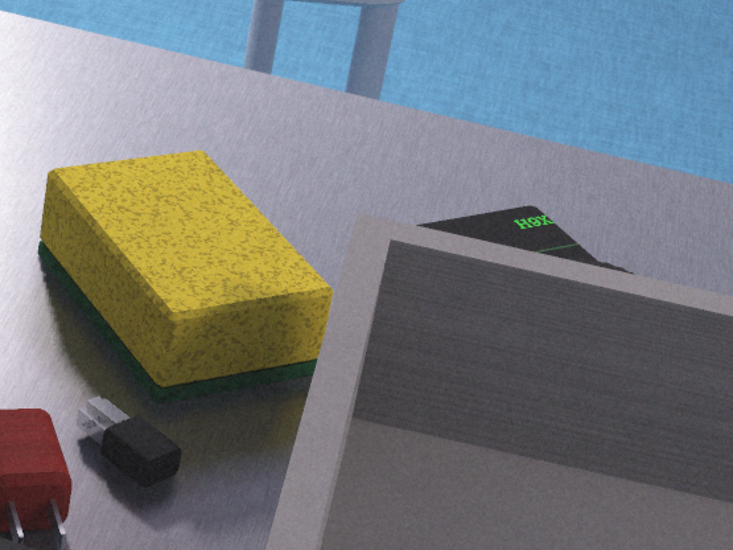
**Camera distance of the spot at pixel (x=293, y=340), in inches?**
32.3 inches

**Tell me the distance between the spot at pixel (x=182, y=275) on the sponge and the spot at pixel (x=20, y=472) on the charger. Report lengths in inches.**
4.4 inches

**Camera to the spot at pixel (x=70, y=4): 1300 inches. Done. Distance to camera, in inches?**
Roughly 105.5 inches. The 1300 inches figure must have the wrong number or unit.

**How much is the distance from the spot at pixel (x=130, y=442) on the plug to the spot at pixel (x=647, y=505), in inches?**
6.9 inches

